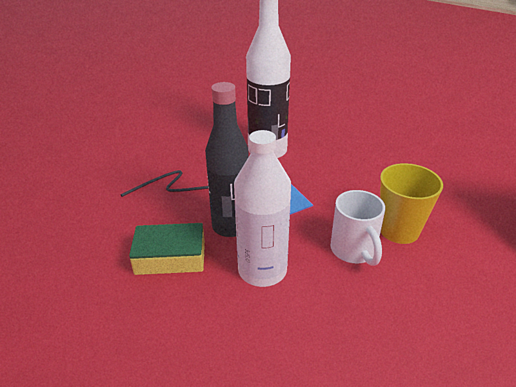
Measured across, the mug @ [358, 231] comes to 6 cm.
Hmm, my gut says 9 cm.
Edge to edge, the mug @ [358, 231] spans 6 cm.
